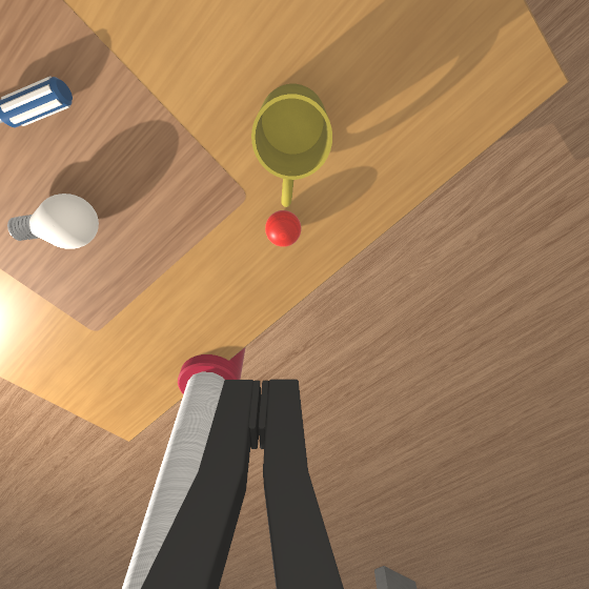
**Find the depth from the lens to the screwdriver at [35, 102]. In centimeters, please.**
35.4

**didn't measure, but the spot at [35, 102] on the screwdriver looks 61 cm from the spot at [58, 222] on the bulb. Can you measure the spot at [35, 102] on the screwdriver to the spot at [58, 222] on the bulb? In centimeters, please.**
10.9

